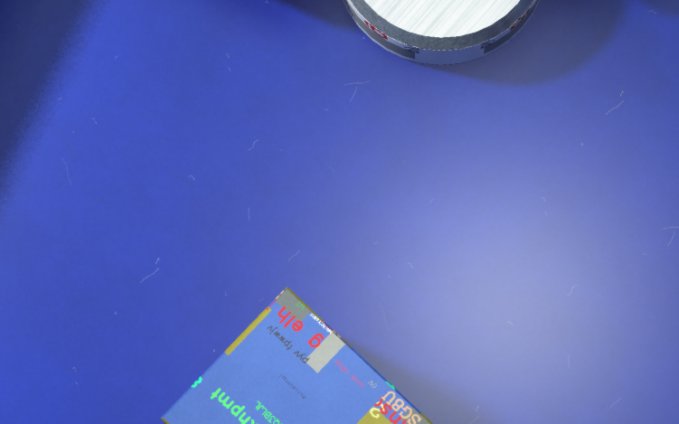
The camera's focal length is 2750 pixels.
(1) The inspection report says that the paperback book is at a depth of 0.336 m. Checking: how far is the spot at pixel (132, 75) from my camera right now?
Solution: 1.101 m
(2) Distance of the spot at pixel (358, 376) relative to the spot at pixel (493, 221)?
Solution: 0.114 m
